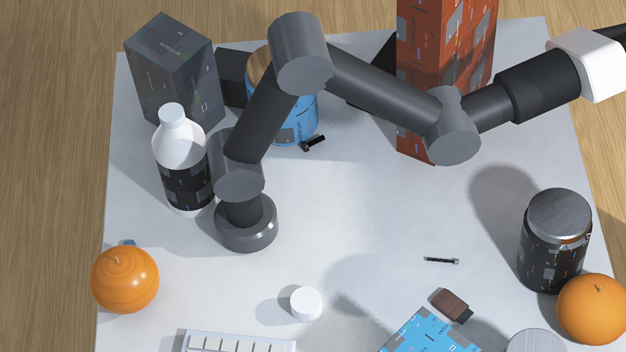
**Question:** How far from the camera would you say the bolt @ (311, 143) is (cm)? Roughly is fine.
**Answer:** 140 centimetres

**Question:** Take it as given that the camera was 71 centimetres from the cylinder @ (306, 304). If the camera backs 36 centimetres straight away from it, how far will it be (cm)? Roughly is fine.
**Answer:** 107 centimetres

